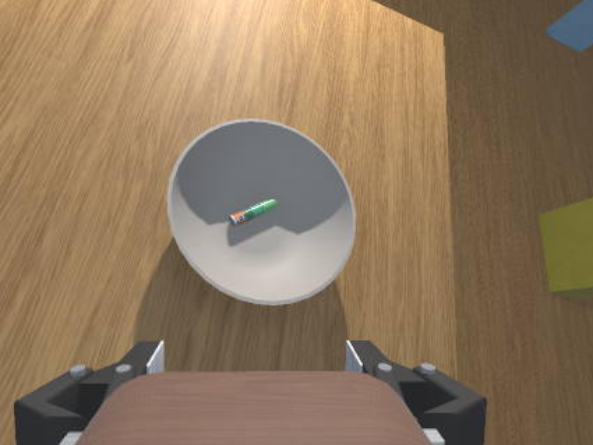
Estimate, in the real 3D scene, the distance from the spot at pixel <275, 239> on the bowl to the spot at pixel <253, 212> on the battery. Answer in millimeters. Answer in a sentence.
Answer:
Between the spot at pixel <275, 239> on the bowl and the spot at pixel <253, 212> on the battery, the distance is 32 millimeters.
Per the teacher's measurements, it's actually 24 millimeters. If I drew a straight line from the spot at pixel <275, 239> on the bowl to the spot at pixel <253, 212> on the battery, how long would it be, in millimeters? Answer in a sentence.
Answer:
From the spot at pixel <275, 239> on the bowl to the spot at pixel <253, 212> on the battery it is 24 millimeters.
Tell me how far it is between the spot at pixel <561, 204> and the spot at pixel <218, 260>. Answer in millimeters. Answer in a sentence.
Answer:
In the real scene, the spot at pixel <561, 204> and the spot at pixel <218, 260> are separated by 1734 millimeters, point to point.
